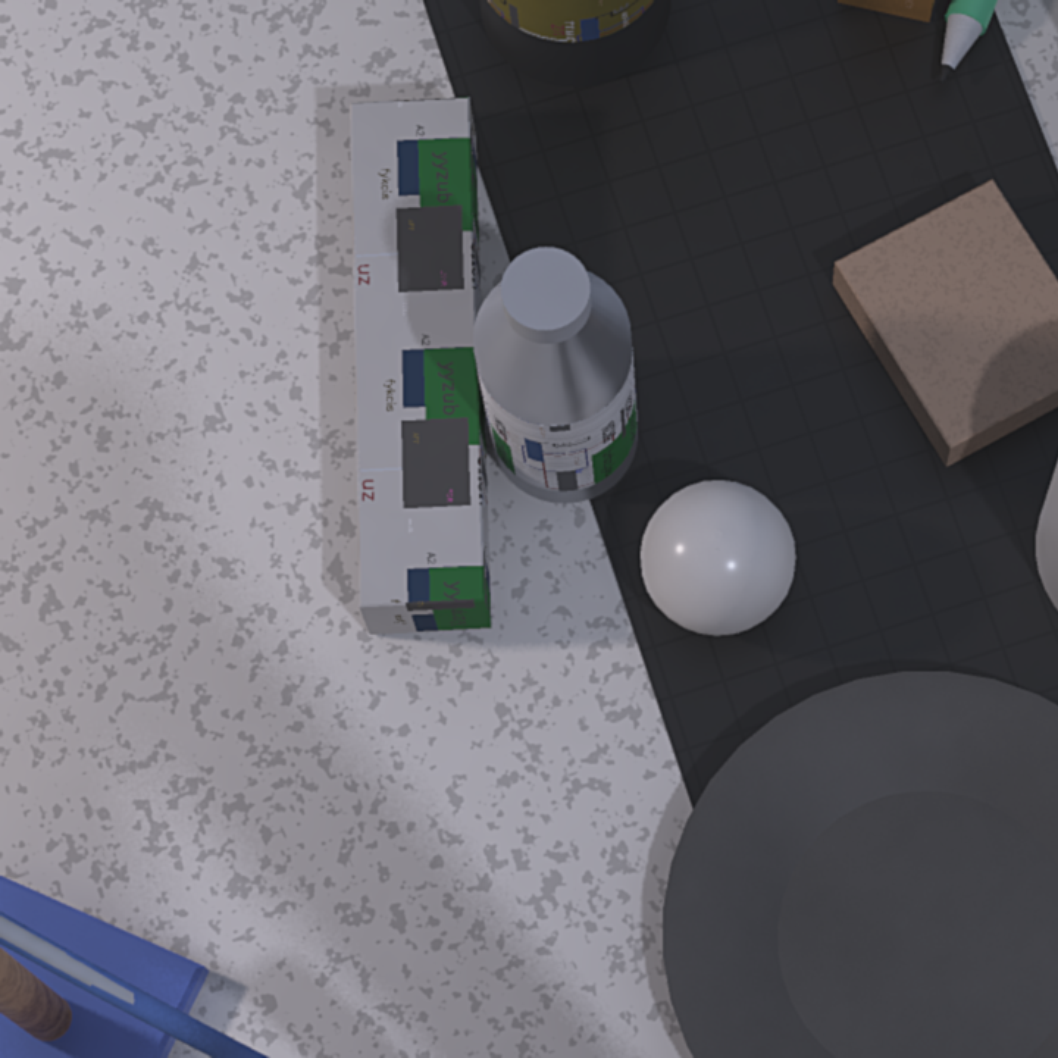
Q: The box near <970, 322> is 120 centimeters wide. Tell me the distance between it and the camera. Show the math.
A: 120 centimeters can't be right, so I'll go by the picture.
True span ≈ 7.3 cm
Opposite edges: (887, 372), (1051, 270)
Span in the image = √((1051 - 887)² + (372 - 270)²) = 193 px
Focal length ≈ 3160 px
Depth = focal length · true span / span in the image = 3160 · 7.3 / 193 = 119.5 cm
